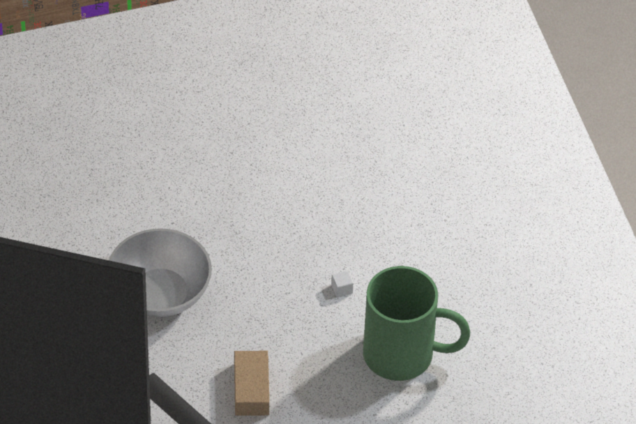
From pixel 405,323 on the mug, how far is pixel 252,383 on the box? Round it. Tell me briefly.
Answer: About 17 centimetres apart.
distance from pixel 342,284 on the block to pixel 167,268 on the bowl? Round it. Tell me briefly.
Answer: Roughly 19 centimetres.
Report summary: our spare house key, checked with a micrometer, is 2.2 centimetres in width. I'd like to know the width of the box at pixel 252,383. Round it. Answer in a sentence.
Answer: My estimate is 3 centimetres.
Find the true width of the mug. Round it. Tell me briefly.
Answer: Somewhere near 9 centimetres.
